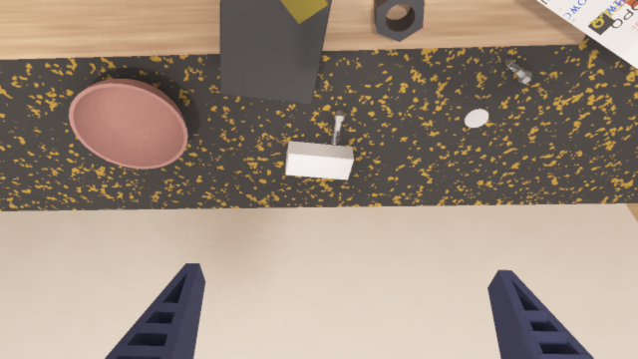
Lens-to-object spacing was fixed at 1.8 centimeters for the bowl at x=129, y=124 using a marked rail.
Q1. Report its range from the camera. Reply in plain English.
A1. That 1.8 centimeters doesn't fit this picture. I'd estimate 38.2 centimeters.

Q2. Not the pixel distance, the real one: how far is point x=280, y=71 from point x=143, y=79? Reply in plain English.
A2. Roughly 11.8 centimeters in a straight line.

